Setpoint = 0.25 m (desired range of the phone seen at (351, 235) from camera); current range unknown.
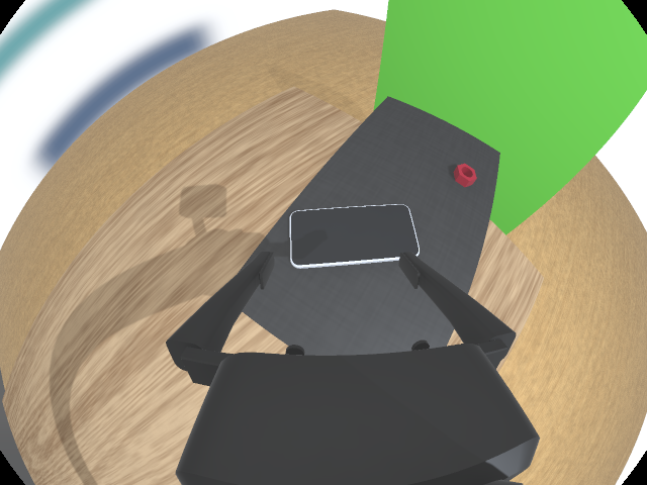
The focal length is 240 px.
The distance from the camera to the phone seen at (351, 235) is 0.282 m.
